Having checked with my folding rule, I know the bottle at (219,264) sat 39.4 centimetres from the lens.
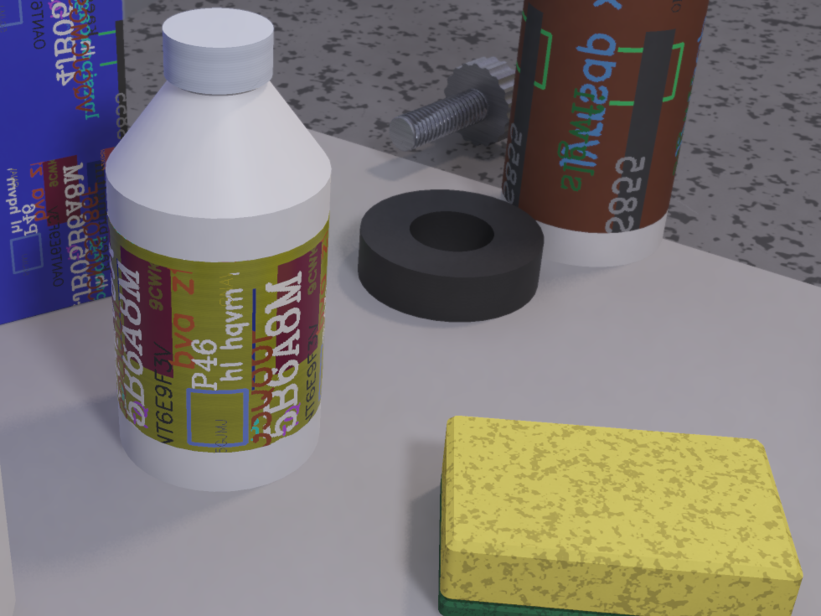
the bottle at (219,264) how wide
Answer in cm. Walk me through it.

Depth ≈ 39.4 cm (as stated)
Edges: (110, 250), (327, 250)
Span in the image = 327 - 110 = 217 px
Focal length ≈ 1380 px
Actual span = depth * span in the image / focal length = 39.4 * 217 / 1380 = 6.2 cm
